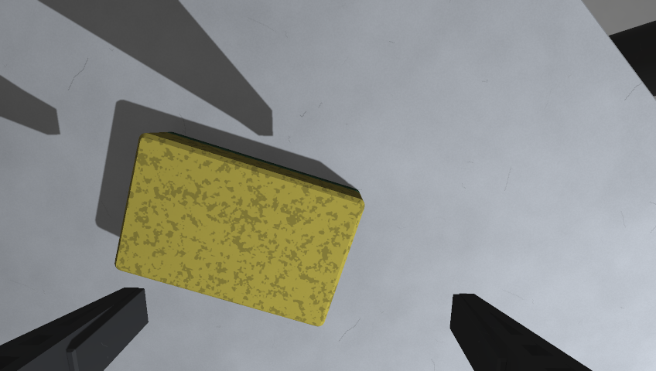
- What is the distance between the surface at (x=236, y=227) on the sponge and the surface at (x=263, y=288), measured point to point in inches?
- 1.4 in
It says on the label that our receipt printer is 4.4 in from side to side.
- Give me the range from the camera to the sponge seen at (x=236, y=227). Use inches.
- 6 in
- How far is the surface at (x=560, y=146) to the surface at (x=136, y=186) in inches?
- 8.8 in
